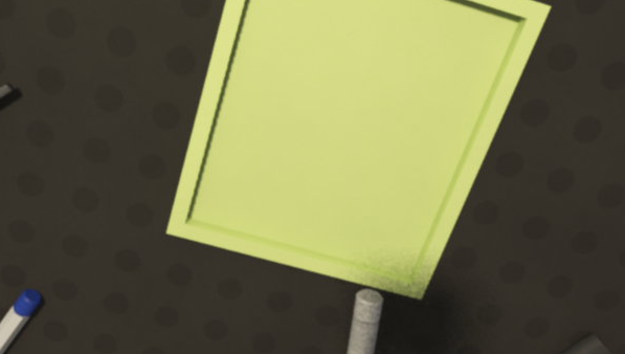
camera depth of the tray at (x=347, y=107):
10.8 in
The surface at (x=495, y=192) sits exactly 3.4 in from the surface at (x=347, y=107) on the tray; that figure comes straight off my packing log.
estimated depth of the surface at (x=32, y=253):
11.9 in
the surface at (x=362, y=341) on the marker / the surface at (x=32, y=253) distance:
6.8 in
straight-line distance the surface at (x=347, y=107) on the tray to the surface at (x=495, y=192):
3.4 in
